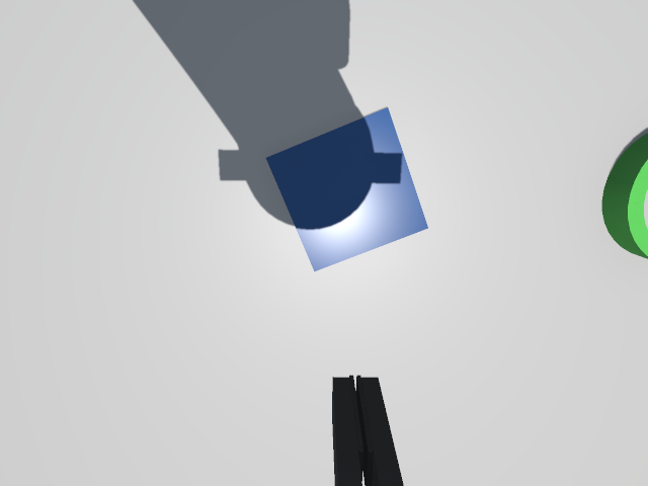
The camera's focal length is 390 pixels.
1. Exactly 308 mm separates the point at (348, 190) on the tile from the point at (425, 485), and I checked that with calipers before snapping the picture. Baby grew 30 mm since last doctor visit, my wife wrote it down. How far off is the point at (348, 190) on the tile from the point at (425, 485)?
I get 308 mm.
